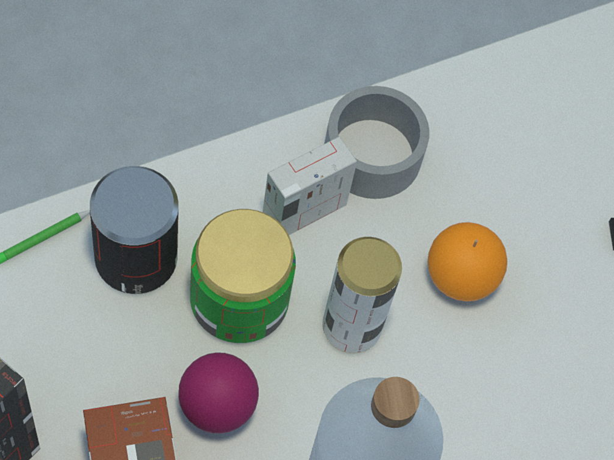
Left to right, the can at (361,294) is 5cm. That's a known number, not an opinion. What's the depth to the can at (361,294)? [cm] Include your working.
Real size = 5.0 cm (from the question)
Edge pixels: (331, 284), (390, 304)
Size in the image = √((390 − 331)² + (304 − 284)²) = 62 px
Focal length ≈ 1510 px
Distance from the camera = focal length × real size / size in the image = 1510 × 5.0 / 62 = 121.8 cm
